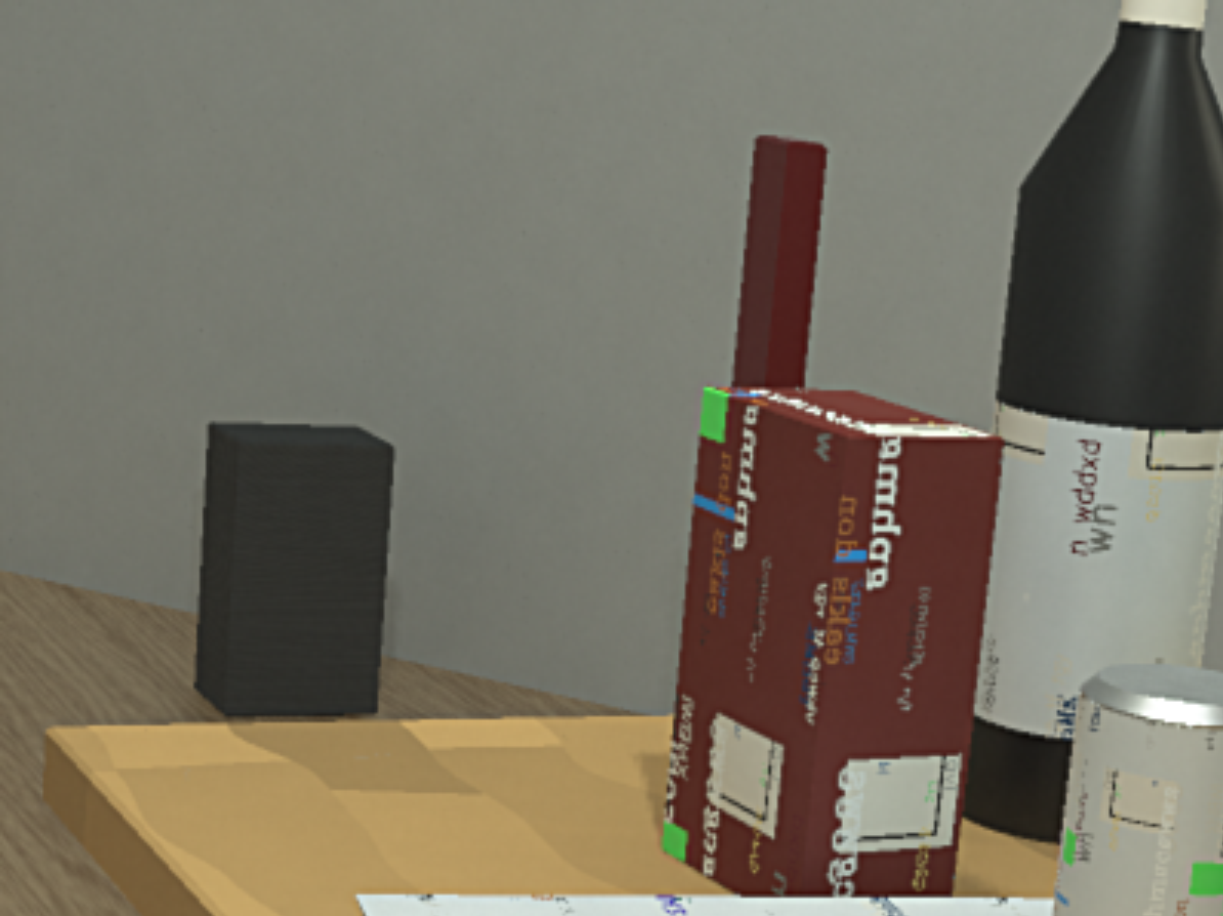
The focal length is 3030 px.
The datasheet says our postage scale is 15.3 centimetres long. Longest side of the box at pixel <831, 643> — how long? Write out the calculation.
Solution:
Distance from the camera ≈ 99.1 cm
Opposite edges: (810, 896), (856, 391)
Apparent size = √((856 - 810)² + (896 - 391)²) = 507 px
True size = distance from the camera · apparent size / focal length = 99.1 · 507 / 3030 = 16.6 cm
